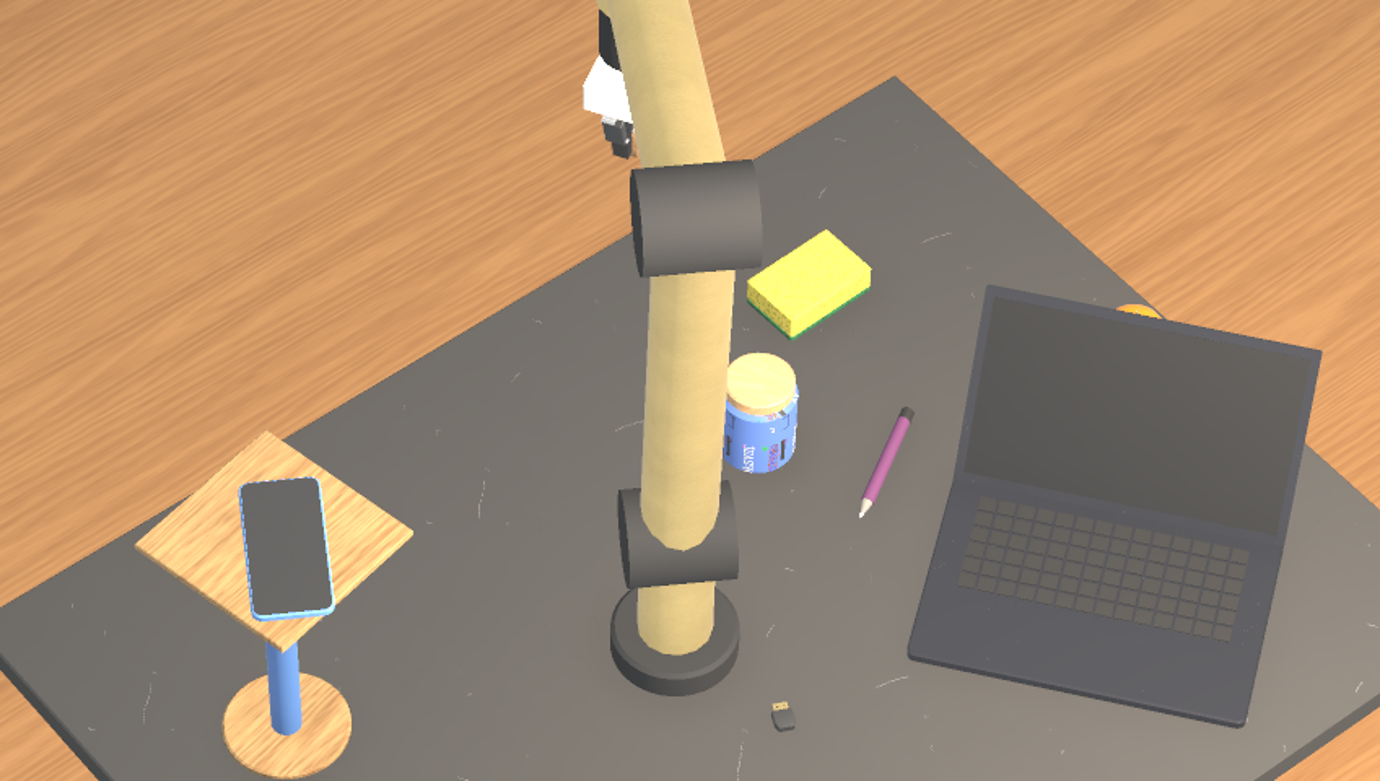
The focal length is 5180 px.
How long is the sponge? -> Somewhere around 11 centimeters.
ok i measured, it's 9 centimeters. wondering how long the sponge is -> Using the given value, 9 centimeters.
